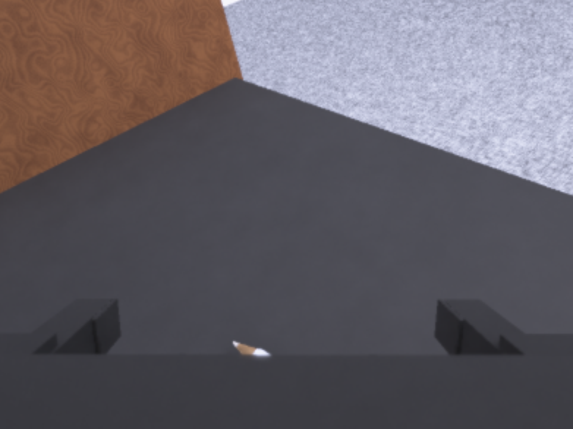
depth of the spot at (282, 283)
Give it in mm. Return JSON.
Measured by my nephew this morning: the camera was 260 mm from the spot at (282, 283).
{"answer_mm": 260}
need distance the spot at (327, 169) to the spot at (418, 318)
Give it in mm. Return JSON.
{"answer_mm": 172}
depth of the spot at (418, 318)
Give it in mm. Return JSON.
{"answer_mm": 221}
